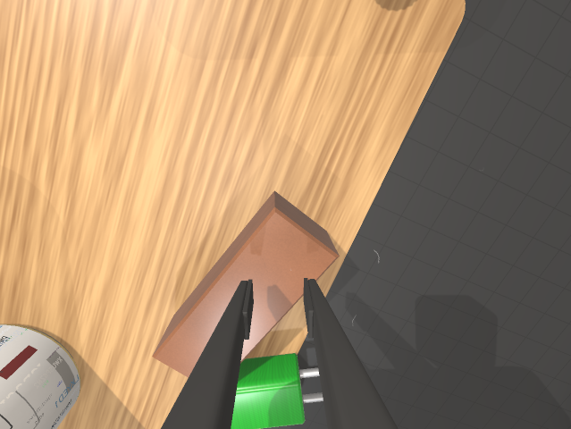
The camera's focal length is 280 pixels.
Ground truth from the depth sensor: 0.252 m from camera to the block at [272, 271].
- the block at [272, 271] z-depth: 0.252 m
